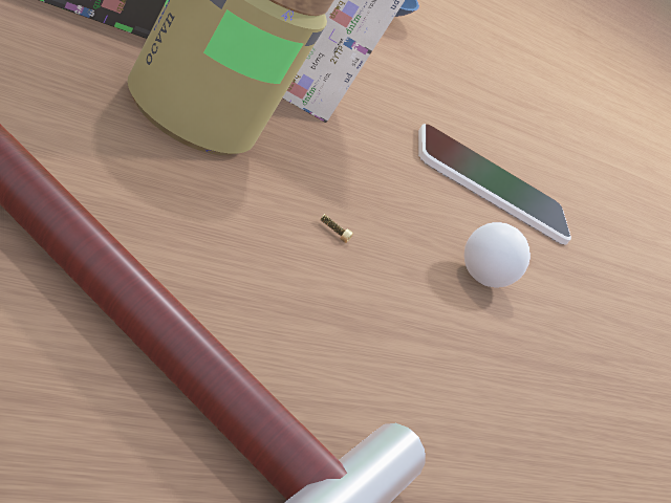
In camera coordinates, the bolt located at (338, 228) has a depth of 57.1 centimetres.
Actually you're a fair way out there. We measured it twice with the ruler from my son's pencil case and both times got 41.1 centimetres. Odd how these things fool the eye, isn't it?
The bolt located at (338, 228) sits 41.1 centimetres from the camera.
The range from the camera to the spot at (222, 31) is 37.3 centimetres.
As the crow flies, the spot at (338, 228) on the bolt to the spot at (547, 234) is 18.7 centimetres.
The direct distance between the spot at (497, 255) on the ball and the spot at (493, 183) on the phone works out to 12.9 centimetres.
